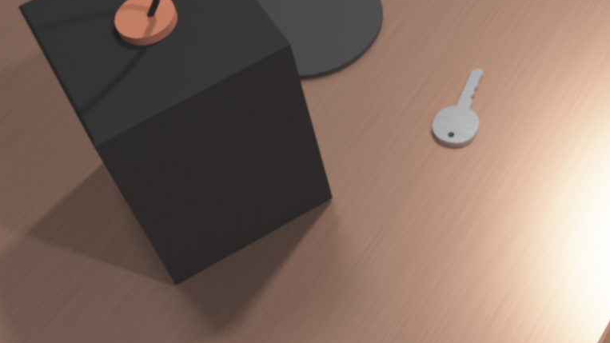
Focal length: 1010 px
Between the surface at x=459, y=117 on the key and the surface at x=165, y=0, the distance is 7.8 inches.
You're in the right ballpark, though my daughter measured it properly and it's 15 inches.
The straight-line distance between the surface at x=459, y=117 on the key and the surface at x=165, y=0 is 15 inches.
